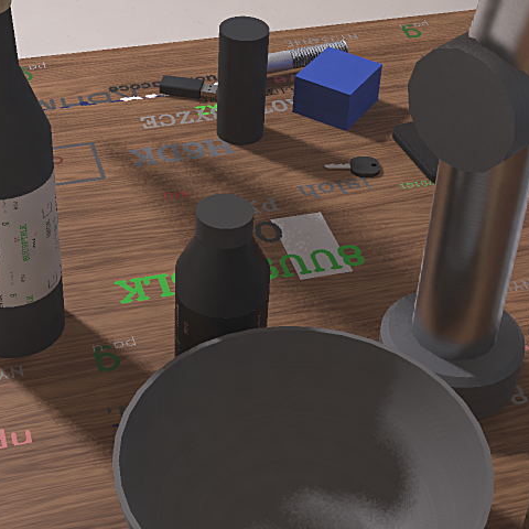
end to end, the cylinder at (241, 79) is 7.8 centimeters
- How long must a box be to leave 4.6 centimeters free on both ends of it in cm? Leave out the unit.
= 17
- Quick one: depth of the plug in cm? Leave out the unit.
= 79.6
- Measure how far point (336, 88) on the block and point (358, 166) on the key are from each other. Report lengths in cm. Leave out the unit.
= 5.6
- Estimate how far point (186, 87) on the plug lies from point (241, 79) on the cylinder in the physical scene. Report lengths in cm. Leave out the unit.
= 7.4
